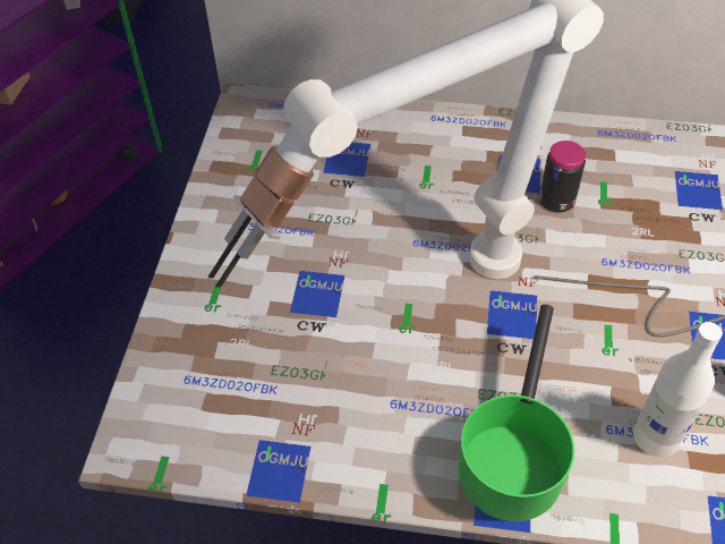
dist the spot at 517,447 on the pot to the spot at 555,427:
0.08 m
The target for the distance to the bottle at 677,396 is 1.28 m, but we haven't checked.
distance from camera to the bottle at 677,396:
1.29 m
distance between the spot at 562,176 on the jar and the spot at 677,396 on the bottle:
0.53 m
